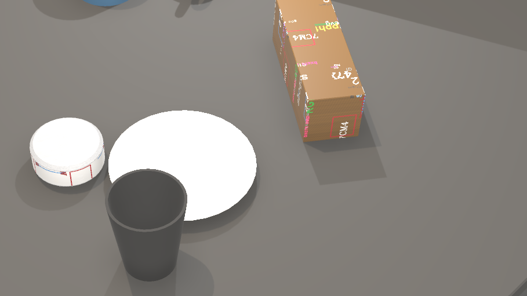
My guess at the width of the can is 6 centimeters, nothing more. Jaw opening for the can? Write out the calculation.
Depth ≈ 115.3 cm
Endpoints: (31, 158), (103, 146)
Size in the image = √((103 − 31)² + (158 − 146)²) = 73 px
Focal length ≈ 1000 px
Real size = depth × size in the image ÷ focal length = 115.3 × 73 ÷ 1000 = 8.4 cm
